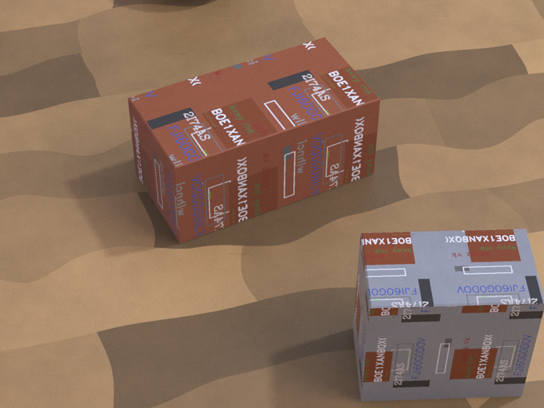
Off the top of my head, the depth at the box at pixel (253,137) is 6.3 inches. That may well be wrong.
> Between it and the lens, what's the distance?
about 27.7 inches
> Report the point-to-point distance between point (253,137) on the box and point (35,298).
about 6.2 inches
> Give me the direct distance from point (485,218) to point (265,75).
about 6.5 inches
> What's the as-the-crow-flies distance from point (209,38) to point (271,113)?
about 7 inches
